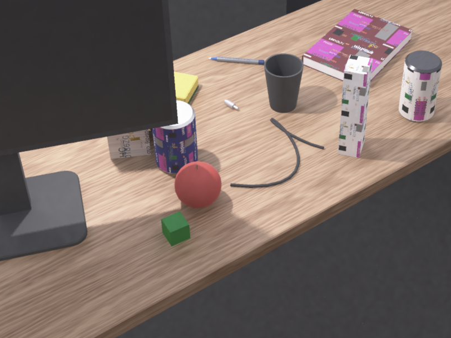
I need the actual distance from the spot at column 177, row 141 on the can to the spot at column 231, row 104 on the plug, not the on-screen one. about 21 centimetres
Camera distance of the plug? about 161 centimetres
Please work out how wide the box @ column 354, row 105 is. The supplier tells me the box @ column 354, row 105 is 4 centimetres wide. 4 centimetres
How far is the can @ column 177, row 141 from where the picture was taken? about 133 centimetres
